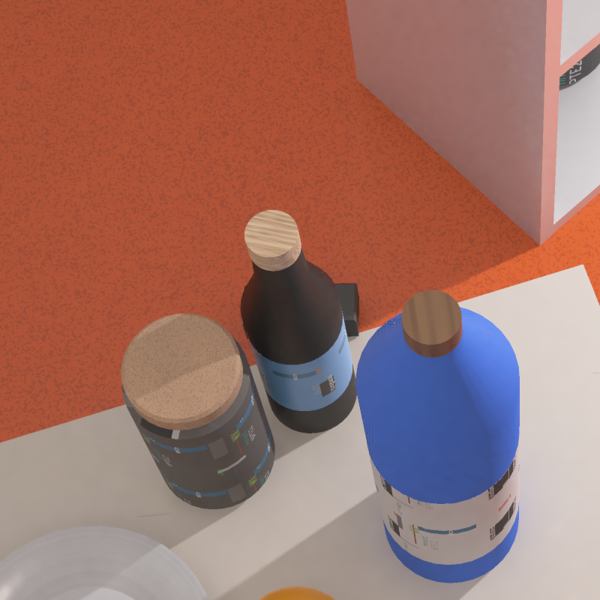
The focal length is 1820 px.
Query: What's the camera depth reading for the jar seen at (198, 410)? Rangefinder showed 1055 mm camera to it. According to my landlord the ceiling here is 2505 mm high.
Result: 1055 mm
